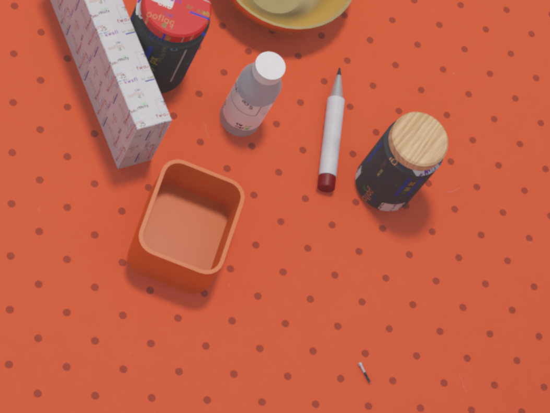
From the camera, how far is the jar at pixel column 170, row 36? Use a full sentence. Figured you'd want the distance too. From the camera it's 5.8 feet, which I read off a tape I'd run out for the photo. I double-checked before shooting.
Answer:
The camera is 5.8 feet from the jar at pixel column 170, row 36.
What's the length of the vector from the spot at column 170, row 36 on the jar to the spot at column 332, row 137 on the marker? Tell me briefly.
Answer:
I get 0.7 feet.
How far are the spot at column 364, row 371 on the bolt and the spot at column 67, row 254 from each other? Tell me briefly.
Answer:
It comes to 1 foot.
